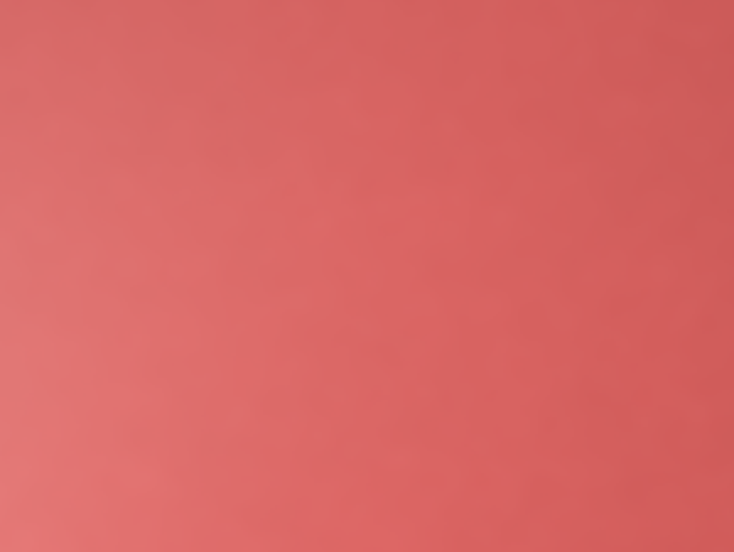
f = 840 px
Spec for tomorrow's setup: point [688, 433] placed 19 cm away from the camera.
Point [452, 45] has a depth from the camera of 17 cm.
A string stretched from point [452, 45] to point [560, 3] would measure 2 cm.
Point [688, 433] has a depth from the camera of 21 cm.
